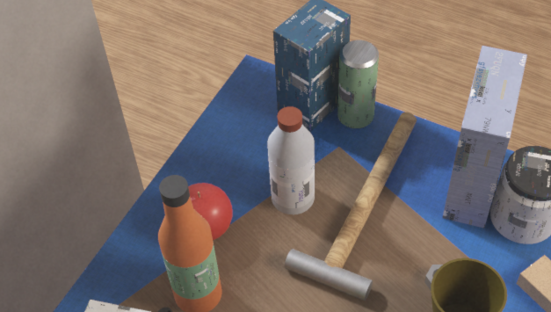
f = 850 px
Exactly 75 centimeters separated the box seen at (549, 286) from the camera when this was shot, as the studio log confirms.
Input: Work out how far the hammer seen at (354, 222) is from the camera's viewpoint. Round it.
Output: 80 centimeters
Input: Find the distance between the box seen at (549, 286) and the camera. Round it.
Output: 75 centimeters
